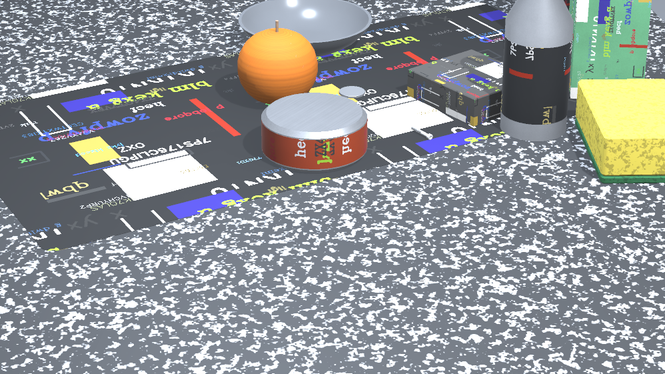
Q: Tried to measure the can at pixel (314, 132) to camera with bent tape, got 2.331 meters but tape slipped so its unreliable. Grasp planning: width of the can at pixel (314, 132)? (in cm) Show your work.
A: Distance ≈ 115.6 cm
Edge pixels: (261, 132), (367, 132)
Apparent span = 367 - 261 = 106 px
Focal length ≈ 1470 px
True span = distance * apparent span / focal length = 115.6 * 106 / 1470 = 8.3 cm
